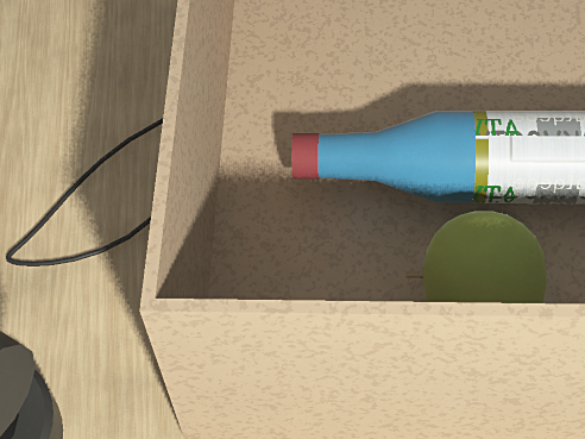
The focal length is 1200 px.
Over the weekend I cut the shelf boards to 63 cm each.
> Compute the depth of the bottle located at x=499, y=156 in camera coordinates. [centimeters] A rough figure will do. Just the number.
75
